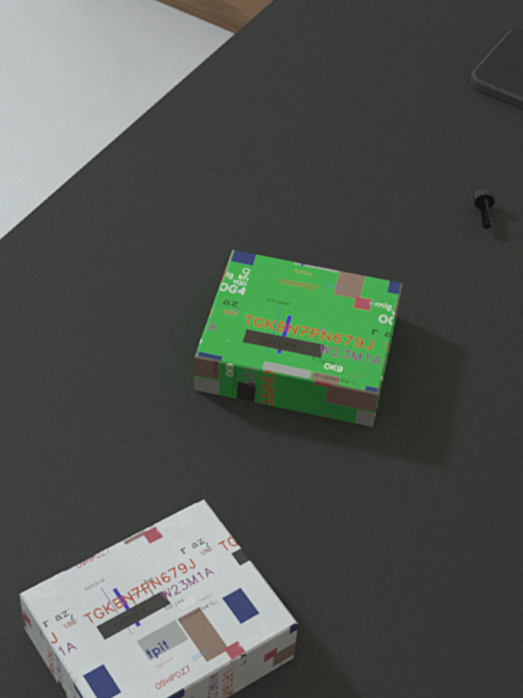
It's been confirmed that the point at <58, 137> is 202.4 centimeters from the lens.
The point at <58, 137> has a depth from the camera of 202.4 centimeters.
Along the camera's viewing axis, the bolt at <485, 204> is 74.8 centimeters out.
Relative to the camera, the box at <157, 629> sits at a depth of 54 centimeters.
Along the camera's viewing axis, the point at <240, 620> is 54.4 centimeters out.
